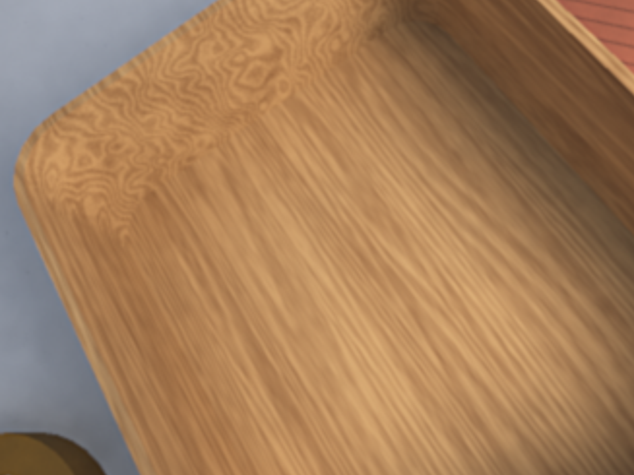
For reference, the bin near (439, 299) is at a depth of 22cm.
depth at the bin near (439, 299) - 22cm
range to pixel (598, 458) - 18.8cm
